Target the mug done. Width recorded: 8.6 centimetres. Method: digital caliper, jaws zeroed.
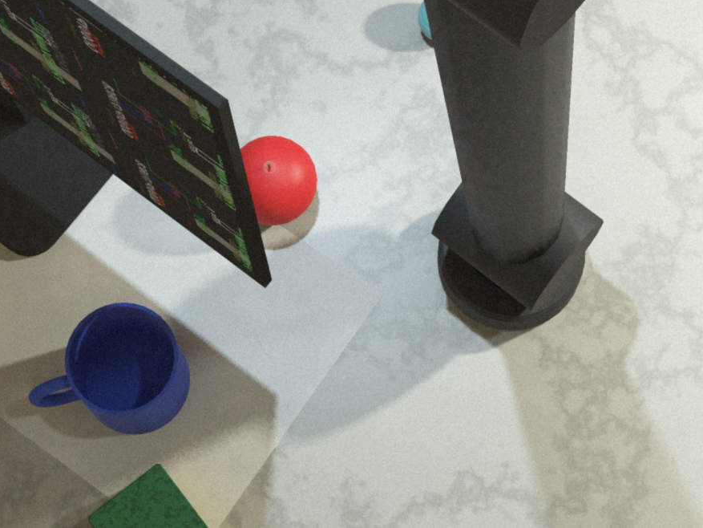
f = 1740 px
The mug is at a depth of 118.9 centimetres.
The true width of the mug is 8.6 centimetres.
